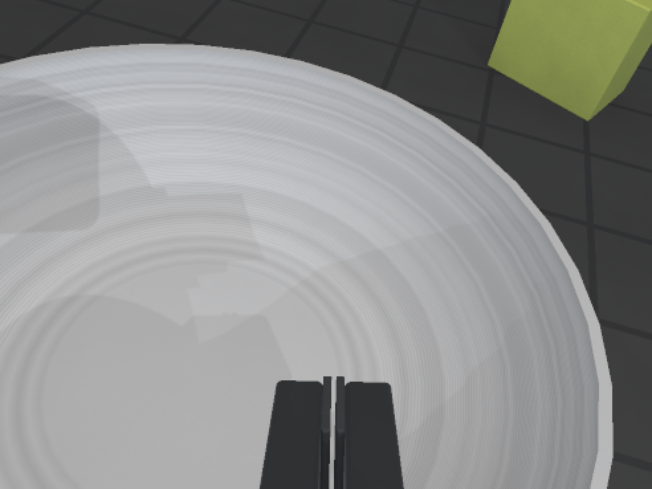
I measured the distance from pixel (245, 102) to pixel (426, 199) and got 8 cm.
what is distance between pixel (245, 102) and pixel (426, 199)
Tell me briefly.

8 cm, going by the figure you gave.

